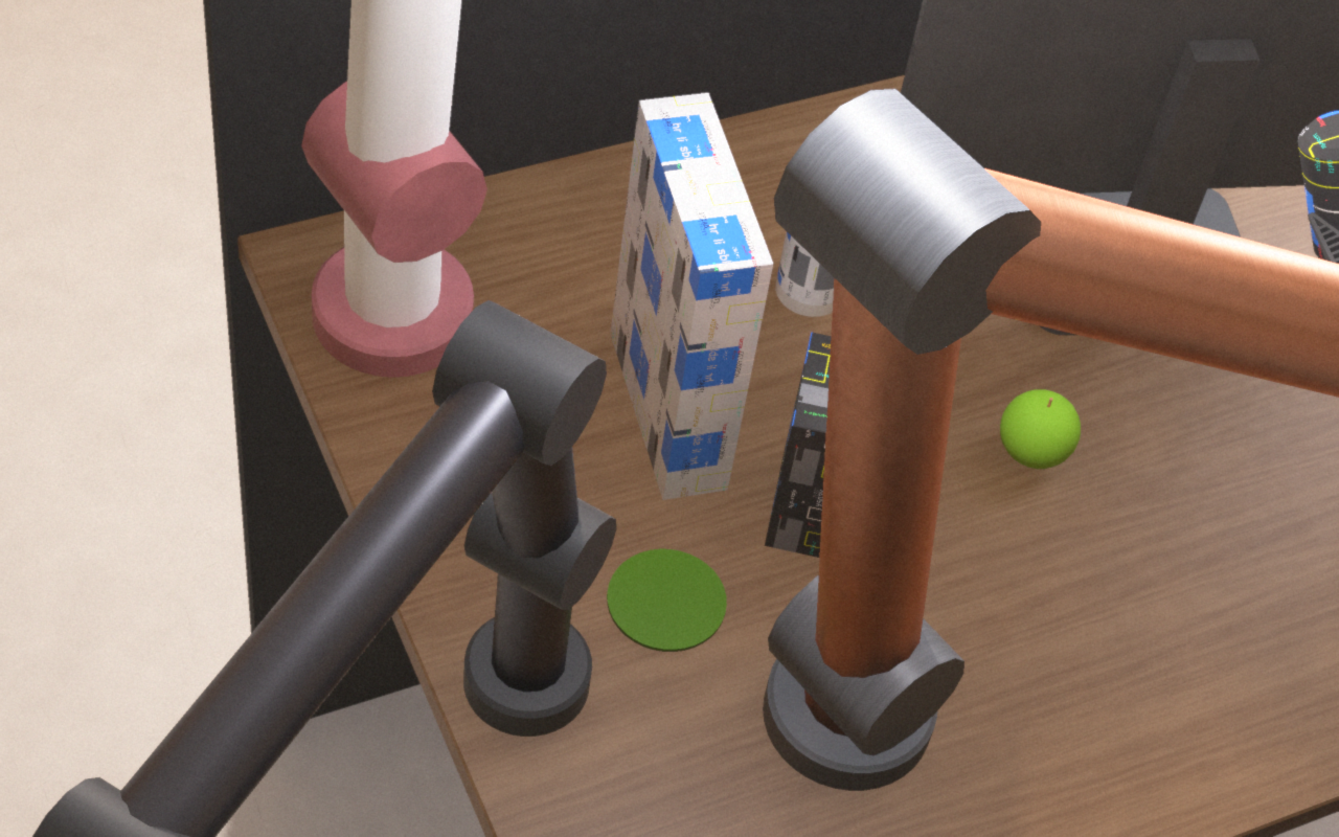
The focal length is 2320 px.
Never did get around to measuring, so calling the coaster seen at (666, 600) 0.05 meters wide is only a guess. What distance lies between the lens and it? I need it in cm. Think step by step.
Real size ≈ 9.5 cm
Edge pixels: (607, 600), (726, 600)
Apparent size = 726 - 607 = 119 px
Depth = focal length × real size / apparent size = 2320 × 9.5 / 119 = 185.2 cm
